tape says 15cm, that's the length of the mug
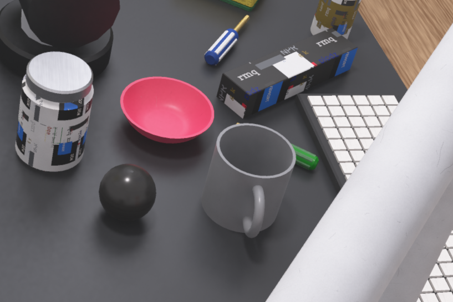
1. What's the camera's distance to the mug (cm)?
~147cm
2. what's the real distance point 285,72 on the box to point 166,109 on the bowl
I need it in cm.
~20cm
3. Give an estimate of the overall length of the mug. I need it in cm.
15cm
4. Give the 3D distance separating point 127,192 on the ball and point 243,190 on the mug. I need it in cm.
~15cm
